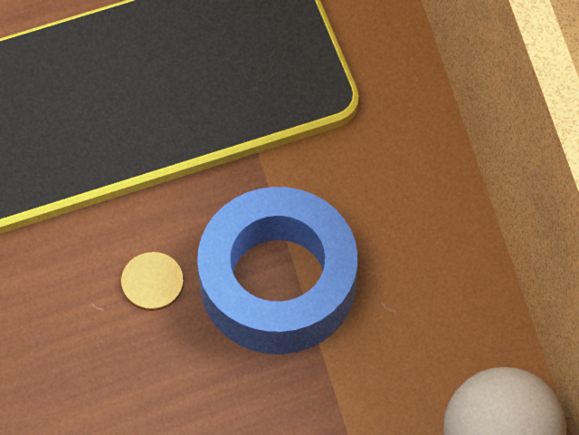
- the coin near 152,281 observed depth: 33.2 inches
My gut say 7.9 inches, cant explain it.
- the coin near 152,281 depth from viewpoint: 33.2 inches
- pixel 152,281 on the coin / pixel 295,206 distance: 2.2 inches
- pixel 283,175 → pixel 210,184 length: 1 inch
